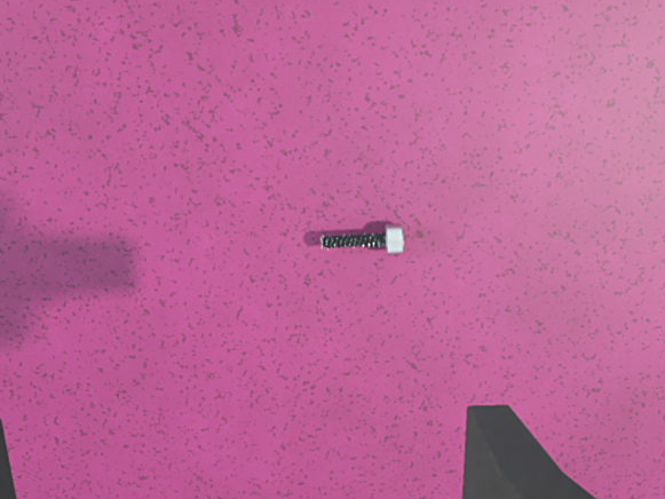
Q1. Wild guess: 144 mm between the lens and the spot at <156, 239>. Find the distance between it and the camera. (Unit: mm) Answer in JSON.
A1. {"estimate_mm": 218}

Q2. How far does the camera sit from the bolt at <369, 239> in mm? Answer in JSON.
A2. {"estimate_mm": 211}

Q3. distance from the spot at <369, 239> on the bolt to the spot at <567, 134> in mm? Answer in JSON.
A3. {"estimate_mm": 81}

